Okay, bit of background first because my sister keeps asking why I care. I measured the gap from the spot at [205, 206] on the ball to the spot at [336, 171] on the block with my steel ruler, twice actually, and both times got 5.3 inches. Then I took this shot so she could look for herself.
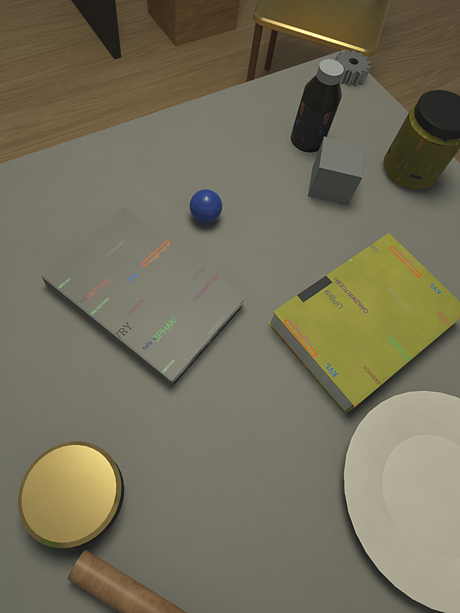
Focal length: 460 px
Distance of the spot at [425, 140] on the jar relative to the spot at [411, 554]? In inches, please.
14.5 inches
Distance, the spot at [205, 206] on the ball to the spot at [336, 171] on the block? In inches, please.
5.3 inches
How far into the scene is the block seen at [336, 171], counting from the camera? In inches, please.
17.9 inches
